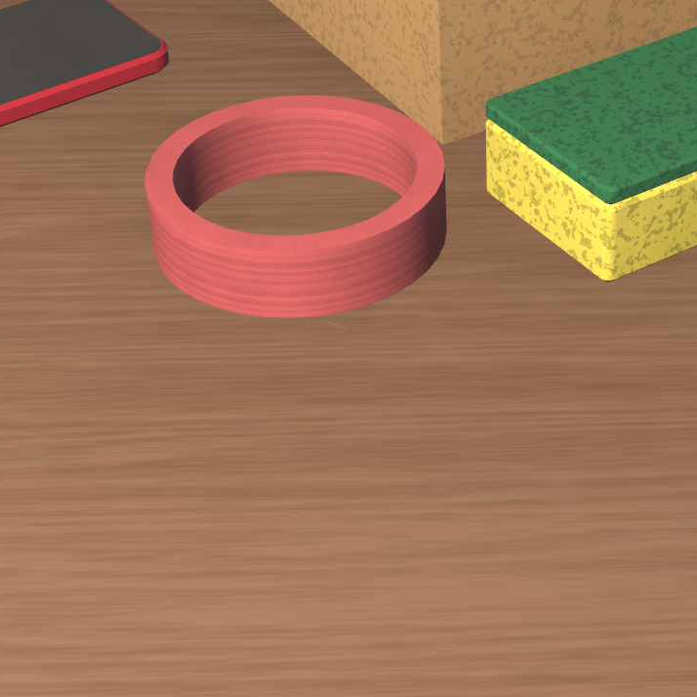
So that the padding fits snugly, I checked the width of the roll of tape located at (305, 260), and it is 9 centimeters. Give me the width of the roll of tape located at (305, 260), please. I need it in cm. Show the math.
Physical size ≈ 9.0 cm (as stated)
There's nothing to calculate: the width is 9.0 cm.
